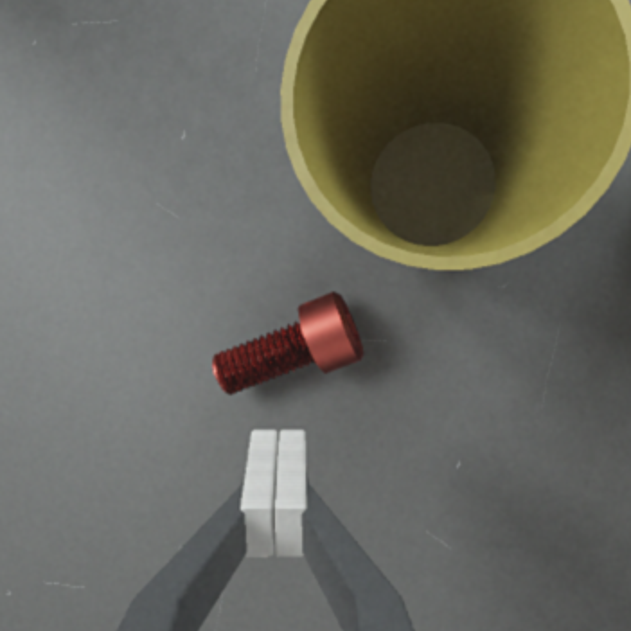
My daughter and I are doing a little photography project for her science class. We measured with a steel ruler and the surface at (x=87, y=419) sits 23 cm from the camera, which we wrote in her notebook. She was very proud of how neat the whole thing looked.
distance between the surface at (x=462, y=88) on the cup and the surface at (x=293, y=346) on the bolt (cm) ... 9.7
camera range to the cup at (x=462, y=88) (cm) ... 17.4
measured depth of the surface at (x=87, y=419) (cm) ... 23
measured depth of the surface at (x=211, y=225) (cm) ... 21.9
